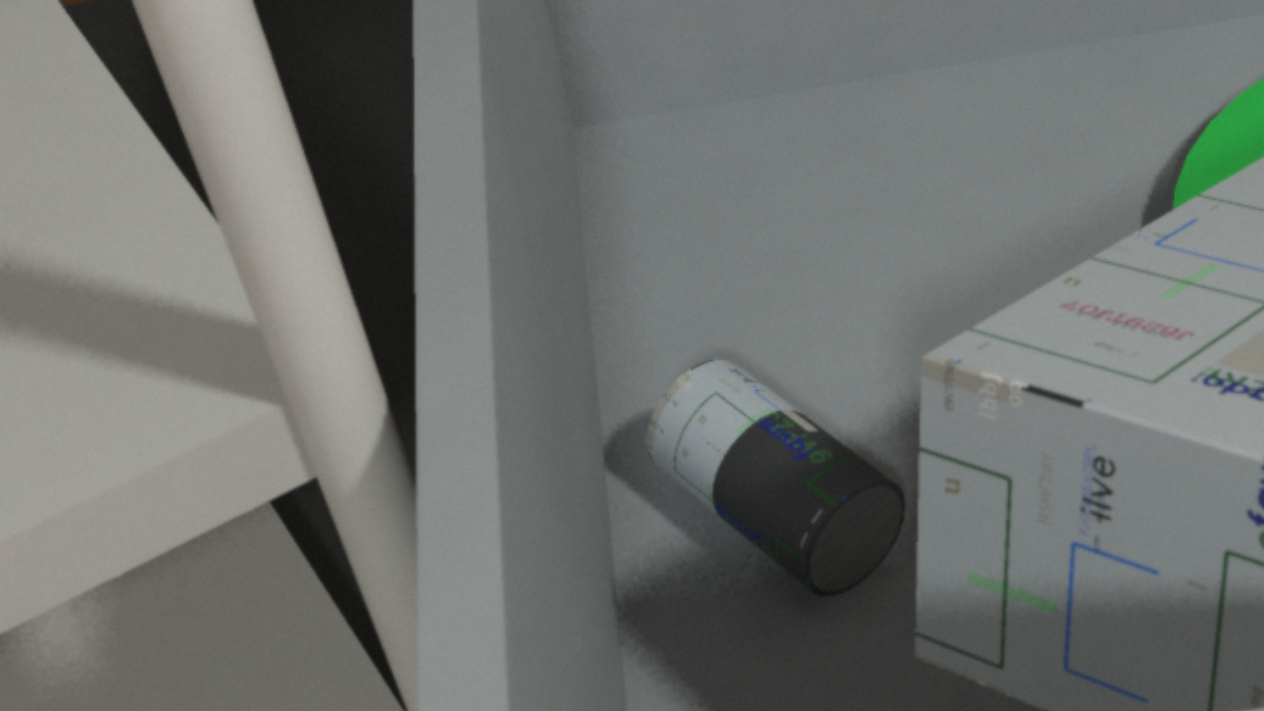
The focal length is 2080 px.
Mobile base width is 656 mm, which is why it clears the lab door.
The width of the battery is 32 mm.
